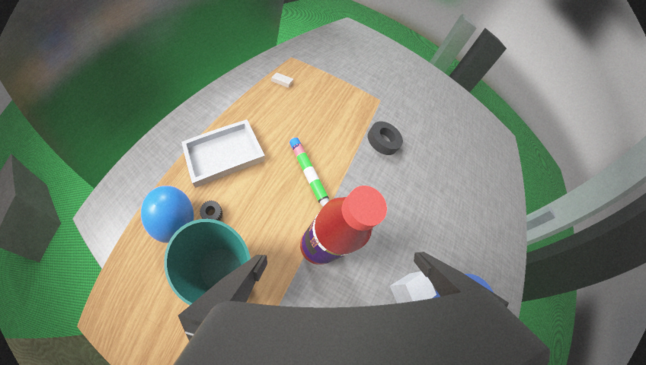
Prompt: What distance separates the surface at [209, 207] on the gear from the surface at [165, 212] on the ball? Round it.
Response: 0.07 metres

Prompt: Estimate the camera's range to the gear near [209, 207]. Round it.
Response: 0.25 metres

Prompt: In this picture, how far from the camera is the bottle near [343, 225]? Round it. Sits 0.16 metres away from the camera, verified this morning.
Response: 0.16 metres

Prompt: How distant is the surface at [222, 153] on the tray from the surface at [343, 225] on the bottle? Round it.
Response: 0.22 metres

